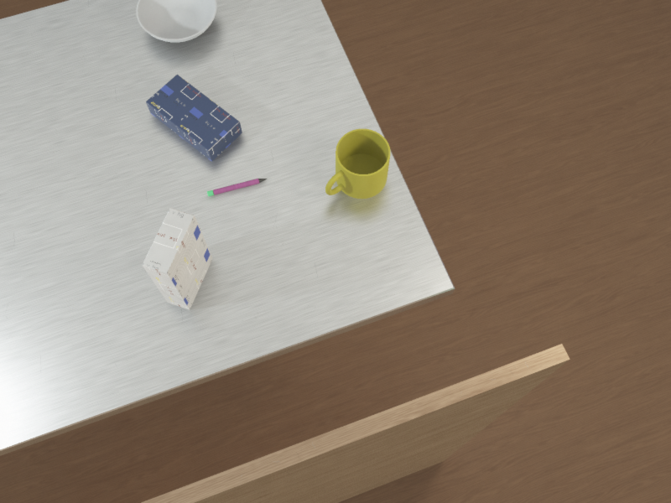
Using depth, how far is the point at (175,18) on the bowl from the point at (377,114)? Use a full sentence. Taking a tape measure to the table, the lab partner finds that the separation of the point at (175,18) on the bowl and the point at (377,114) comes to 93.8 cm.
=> The distance from the point at (175,18) on the bowl to the point at (377,114) is 93.8 cm.
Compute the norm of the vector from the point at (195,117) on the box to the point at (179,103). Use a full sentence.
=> In the real scene, the point at (195,117) on the box and the point at (179,103) are separated by 4.2 cm, point to point.
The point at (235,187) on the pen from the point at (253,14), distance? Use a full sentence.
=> A string stretched from the point at (235,187) on the pen to the point at (253,14) would measure 37.9 cm.
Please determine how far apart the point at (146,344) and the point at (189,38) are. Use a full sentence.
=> The segment joining the point at (146,344) and the point at (189,38) has a length of 56.8 cm.
